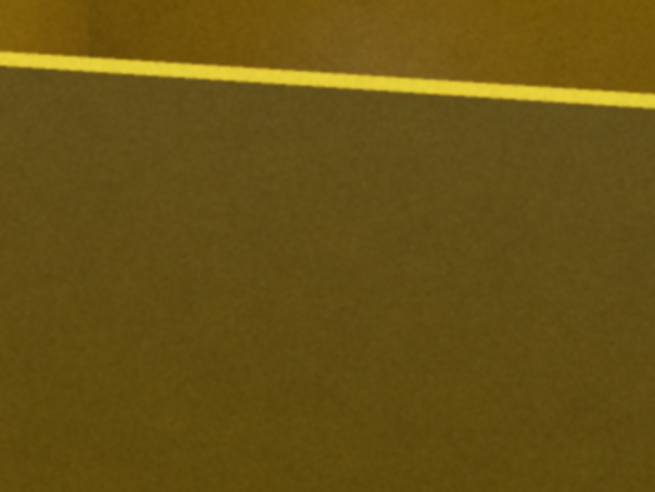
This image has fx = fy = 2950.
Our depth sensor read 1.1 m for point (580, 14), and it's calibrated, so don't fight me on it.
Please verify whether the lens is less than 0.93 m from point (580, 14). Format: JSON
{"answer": false}

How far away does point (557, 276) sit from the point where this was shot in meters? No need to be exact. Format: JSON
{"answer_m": 0.63}

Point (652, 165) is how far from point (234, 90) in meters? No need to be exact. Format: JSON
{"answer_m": 0.09}

